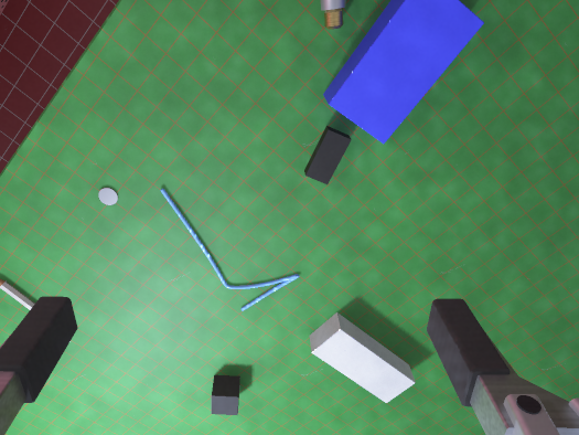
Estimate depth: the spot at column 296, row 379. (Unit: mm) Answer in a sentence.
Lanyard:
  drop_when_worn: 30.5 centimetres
That's 535 mm.

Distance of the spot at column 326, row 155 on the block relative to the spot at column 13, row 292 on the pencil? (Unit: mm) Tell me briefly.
359 mm

